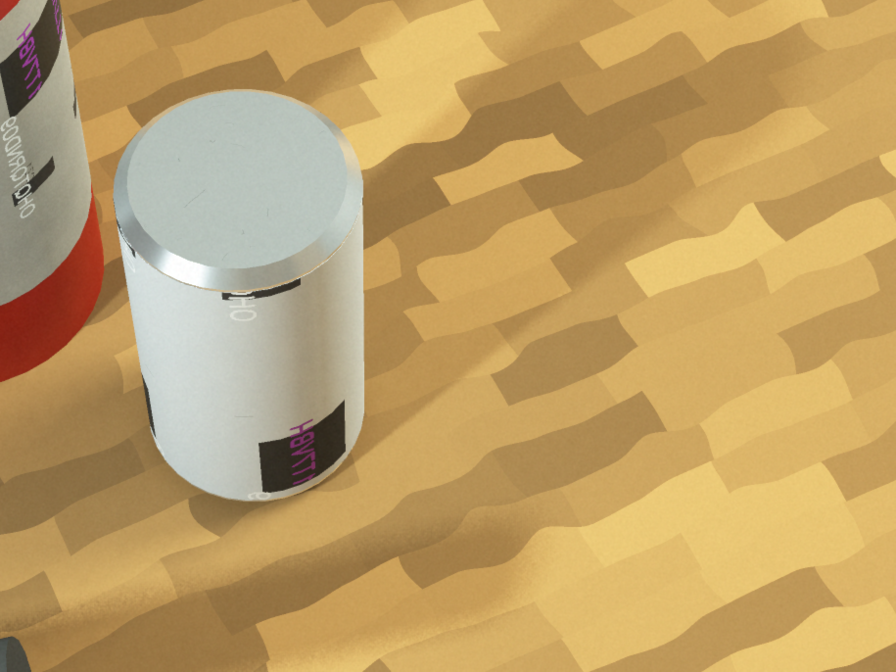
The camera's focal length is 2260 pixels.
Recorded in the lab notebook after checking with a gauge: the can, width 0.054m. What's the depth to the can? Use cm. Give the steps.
Actual size = 5.4 cm (as stated)
Edges: (129, 296), (362, 294)
Apparent size = √((362 − 129)² + (296 − 294)²) = 233 px
Distance = focal length × actual size / apparent size = 2260 × 5.4 / 233 = 52.4 cm
